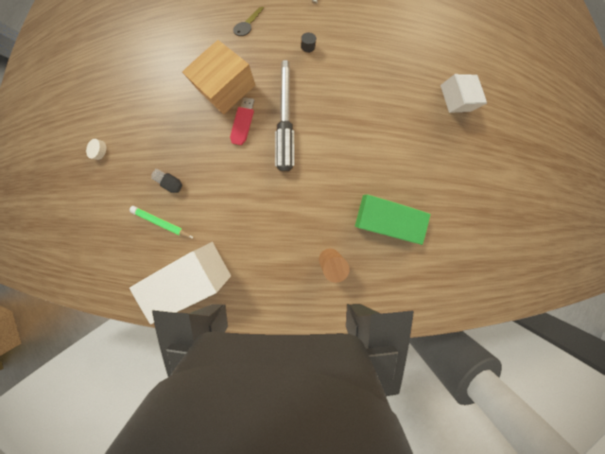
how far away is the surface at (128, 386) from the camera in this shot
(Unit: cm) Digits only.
43.5
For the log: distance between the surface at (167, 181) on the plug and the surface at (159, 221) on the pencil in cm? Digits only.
4.6
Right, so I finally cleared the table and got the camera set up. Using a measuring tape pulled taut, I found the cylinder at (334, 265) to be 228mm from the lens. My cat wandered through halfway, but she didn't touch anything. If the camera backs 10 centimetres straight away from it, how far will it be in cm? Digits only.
32.8
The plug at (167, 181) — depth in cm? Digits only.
24.6
